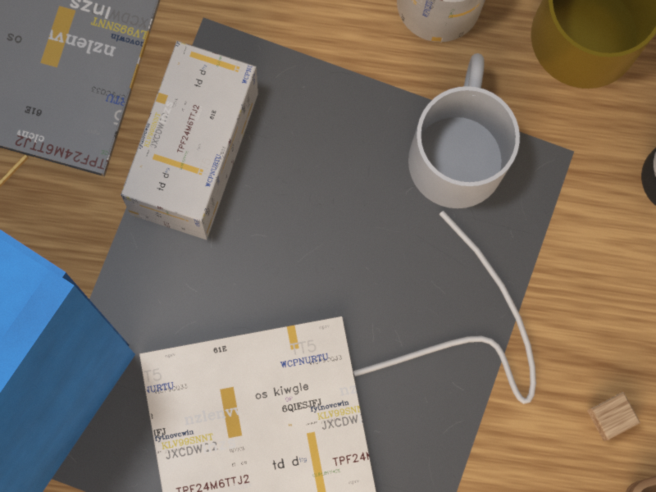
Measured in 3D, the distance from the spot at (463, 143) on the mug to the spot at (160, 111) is 0.244 metres.
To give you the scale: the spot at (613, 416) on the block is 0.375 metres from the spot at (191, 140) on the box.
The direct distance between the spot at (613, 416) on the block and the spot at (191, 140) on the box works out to 0.375 metres.
